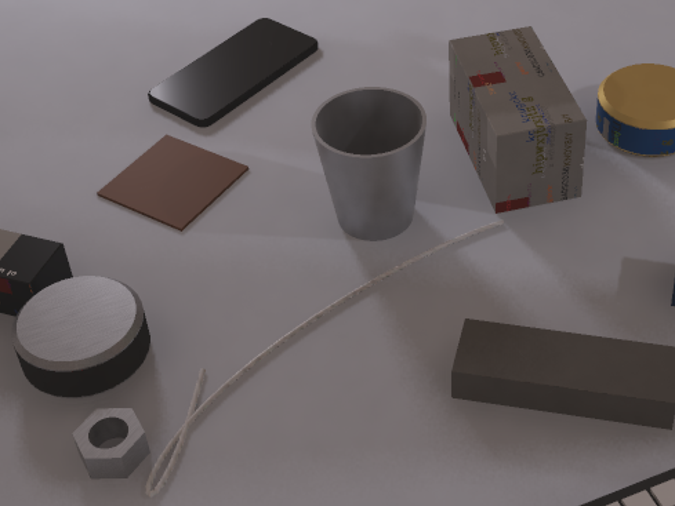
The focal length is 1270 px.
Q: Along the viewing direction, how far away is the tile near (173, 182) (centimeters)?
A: 99.1
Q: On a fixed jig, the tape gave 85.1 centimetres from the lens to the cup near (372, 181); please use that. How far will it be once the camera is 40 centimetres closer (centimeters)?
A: 45.1
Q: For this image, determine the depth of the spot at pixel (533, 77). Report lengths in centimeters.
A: 90.8
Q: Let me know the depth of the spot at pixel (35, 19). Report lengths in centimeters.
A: 114
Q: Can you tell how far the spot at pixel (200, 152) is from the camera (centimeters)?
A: 98.3
